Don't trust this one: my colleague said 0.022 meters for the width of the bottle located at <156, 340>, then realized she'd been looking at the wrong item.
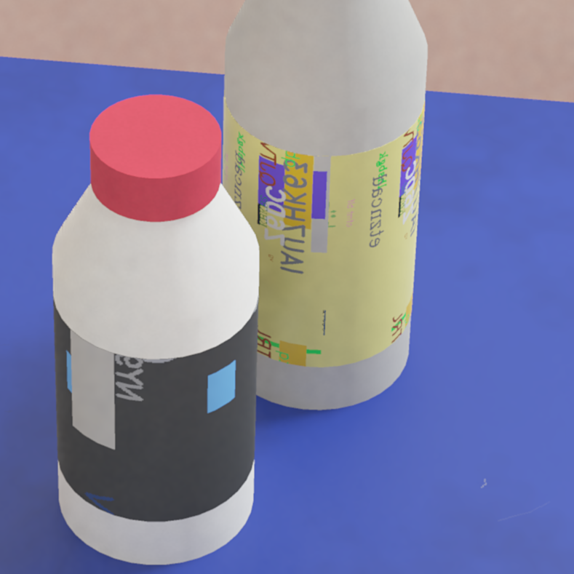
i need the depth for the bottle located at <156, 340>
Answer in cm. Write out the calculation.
True span ≈ 4.8 cm
Opposite edges: (54, 329), (257, 329)
Span in the image = 257 - 54 = 203 px
Focal length ≈ 3480 px
Depth = focal length · true span / span in the image = 3480 · 4.8 / 203 = 82.3 cm
